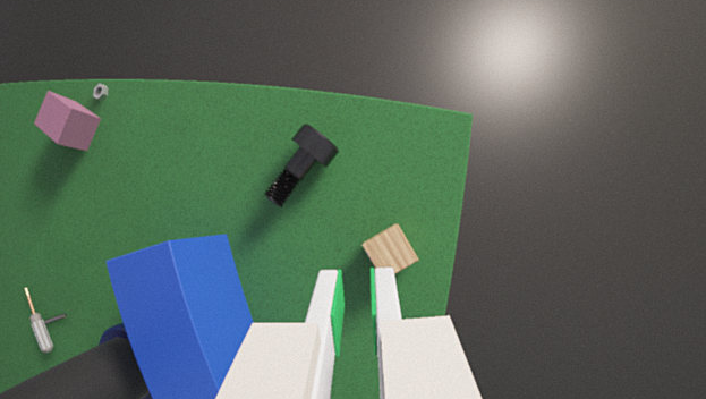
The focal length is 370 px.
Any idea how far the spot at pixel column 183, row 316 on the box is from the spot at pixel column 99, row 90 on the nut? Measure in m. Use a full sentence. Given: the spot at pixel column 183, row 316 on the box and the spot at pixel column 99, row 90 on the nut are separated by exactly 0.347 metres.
The vector from the spot at pixel column 183, row 316 on the box to the spot at pixel column 99, row 90 on the nut has a length of 0.347 m.
